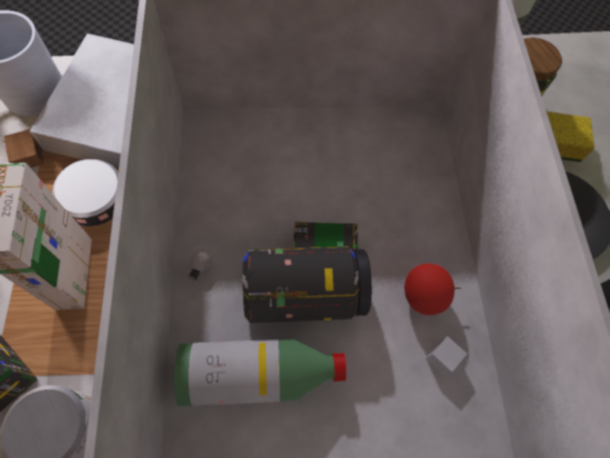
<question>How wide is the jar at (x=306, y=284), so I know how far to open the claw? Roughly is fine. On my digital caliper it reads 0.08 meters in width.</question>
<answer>0.08 meters</answer>
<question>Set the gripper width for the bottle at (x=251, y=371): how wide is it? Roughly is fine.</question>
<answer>0.06 meters</answer>
